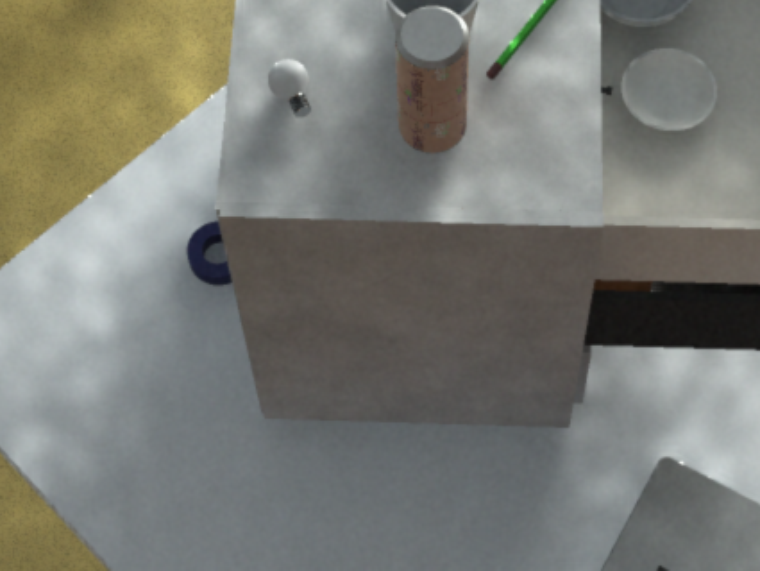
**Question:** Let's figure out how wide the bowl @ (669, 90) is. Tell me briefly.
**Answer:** It's about 0.08 meters across.

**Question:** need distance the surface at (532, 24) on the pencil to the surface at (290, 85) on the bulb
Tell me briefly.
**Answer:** Around 0.2 meters, point to point.

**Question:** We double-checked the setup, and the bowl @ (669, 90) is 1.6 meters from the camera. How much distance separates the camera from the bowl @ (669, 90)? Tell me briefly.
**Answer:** 1.6 meters from the camera.

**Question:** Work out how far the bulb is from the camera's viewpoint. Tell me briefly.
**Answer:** The depth is 1.43 meters.

